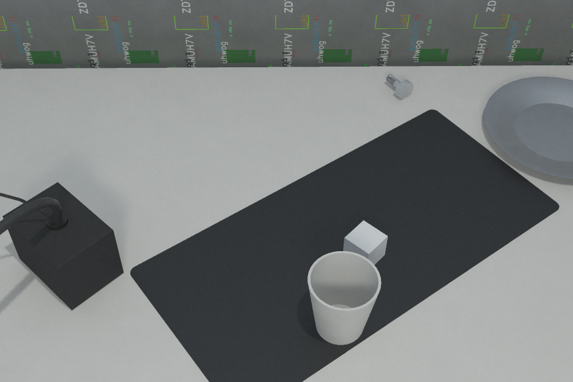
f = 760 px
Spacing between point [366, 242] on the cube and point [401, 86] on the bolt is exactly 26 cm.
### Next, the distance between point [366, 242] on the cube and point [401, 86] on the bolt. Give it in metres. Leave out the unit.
0.26

